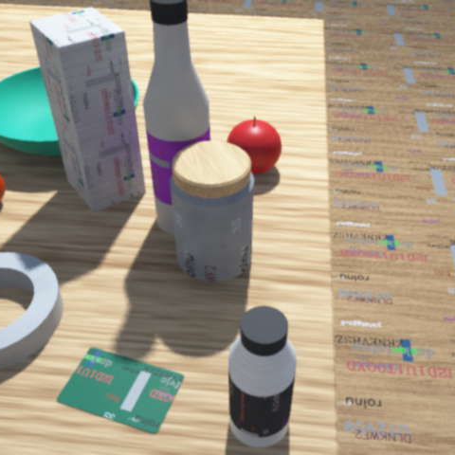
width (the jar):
7 cm.
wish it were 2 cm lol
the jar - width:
7 cm.
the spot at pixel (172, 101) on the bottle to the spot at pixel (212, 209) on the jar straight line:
10 cm.
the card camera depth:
44 cm.
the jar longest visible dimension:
13 cm.
